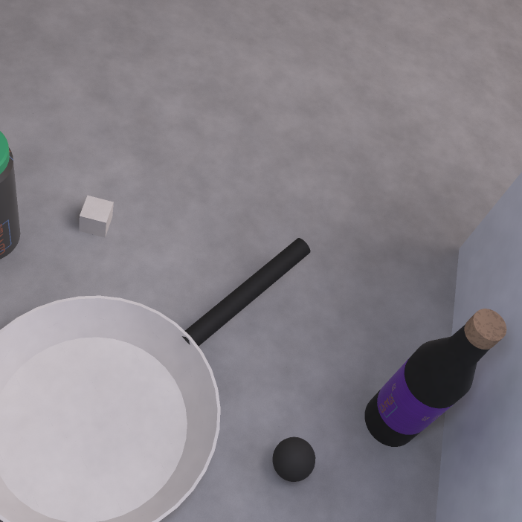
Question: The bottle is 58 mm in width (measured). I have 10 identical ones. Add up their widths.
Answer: That would be 580 mm.

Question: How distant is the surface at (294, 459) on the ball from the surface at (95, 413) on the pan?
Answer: A straight line from the surface at (95, 413) on the pan to the surface at (294, 459) on the ball would be 201 mm long.

